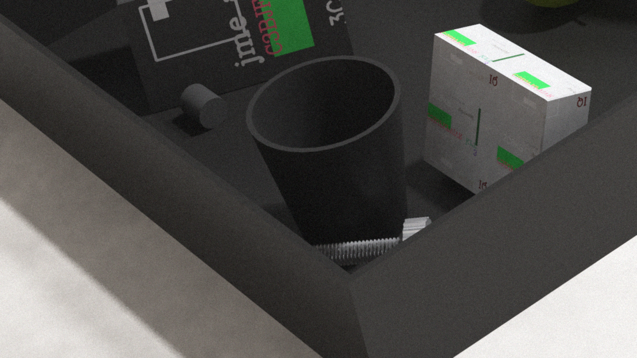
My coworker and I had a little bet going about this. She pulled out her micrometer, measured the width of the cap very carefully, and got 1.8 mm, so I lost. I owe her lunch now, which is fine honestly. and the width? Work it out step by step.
1.8 mm can't be right, so I'll go by the picture.
Depth: about 124.9 cm
Edges: (194, 119), (213, 92)
Span in pixels = sqrt((213 - 194)^2 + (119 - 92)^2) = 33 px
Focal length: about 2310 px
Actual span = depth * span in pixels / focal length = 124.9 * 33 / 2310 = 1.8 cm
